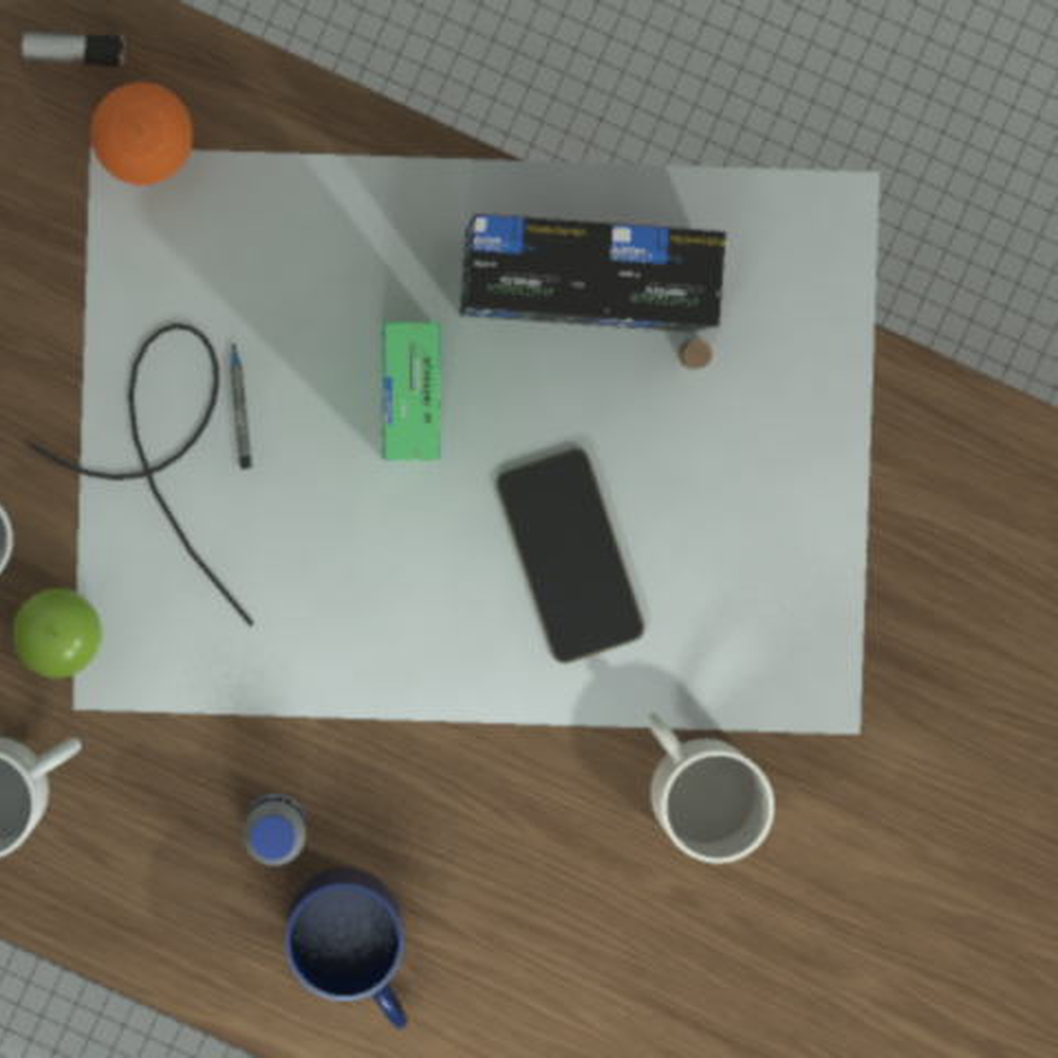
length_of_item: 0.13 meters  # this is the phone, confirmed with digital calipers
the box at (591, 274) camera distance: 2.48 meters.
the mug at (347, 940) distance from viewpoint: 2.68 meters.
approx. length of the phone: 0.13 meters.
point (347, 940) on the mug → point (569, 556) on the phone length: 0.29 meters.
